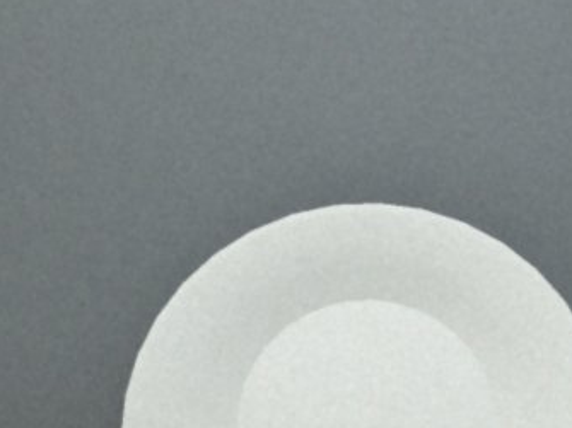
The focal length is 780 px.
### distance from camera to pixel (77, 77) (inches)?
Estimated at 11.1 inches.

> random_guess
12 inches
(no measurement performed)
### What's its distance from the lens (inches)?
It's about 11.1 inches away.

